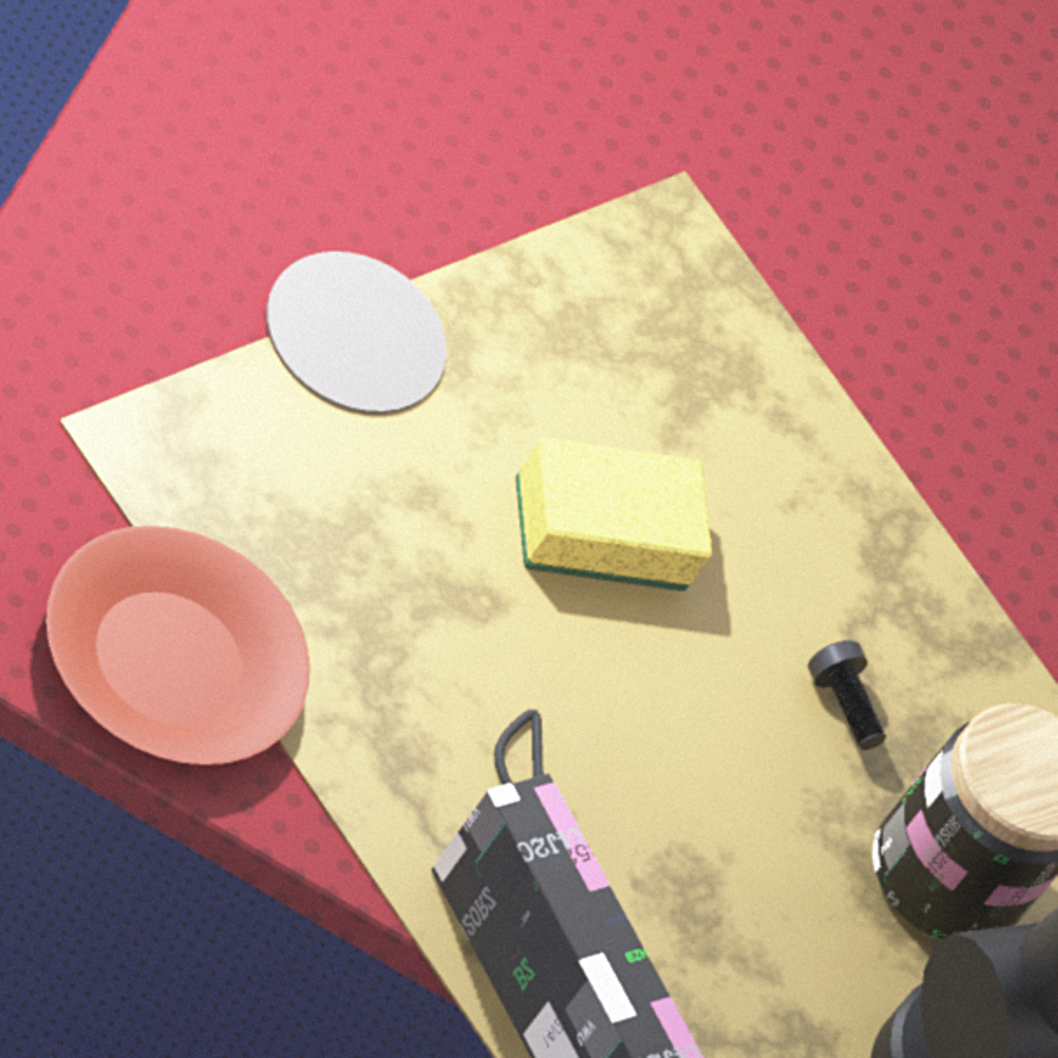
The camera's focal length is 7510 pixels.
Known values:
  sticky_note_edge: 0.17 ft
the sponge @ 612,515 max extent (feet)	0.3
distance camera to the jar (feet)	12.5
